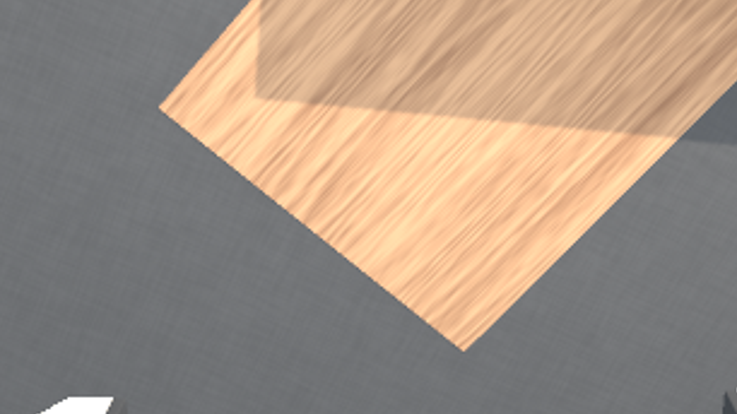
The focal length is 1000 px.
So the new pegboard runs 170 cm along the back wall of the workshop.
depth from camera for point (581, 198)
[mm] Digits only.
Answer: 505
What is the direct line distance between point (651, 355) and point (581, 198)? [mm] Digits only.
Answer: 100
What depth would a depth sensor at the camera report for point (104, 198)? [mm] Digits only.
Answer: 512
